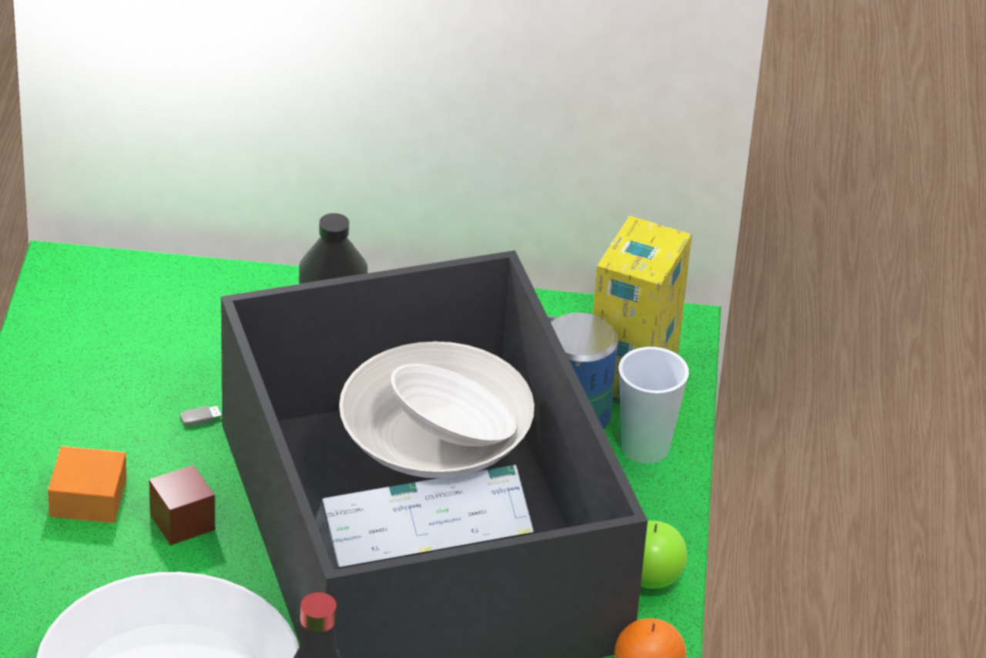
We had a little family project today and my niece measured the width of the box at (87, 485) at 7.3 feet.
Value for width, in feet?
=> About 0.2 feet, going by the photo. Is 7.3 feet a typo?
